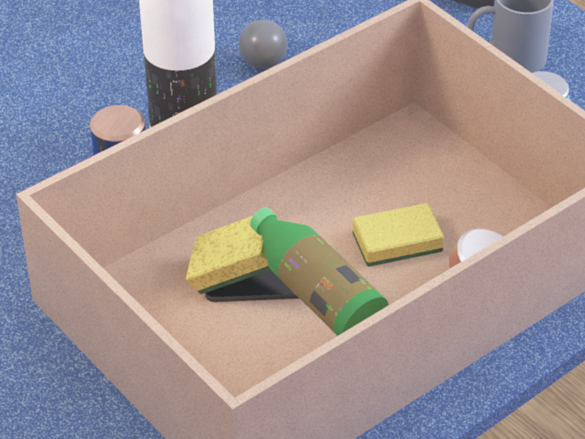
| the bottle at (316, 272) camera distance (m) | 1.94 |
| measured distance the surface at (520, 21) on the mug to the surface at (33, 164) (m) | 0.67 |
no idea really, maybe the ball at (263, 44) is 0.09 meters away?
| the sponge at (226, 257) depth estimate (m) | 2.05 |
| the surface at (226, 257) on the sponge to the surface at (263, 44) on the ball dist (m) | 0.42 |
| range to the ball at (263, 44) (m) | 2.35 |
